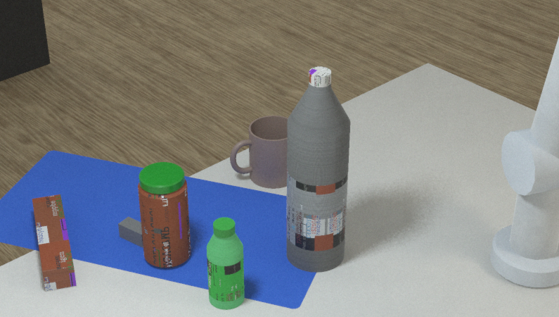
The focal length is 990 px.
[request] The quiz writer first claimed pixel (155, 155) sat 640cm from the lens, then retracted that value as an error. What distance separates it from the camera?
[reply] approximately 319cm
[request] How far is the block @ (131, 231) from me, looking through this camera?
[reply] approximately 152cm
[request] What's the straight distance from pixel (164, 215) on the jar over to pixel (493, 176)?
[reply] approximately 59cm
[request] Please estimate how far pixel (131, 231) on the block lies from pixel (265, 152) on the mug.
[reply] approximately 26cm
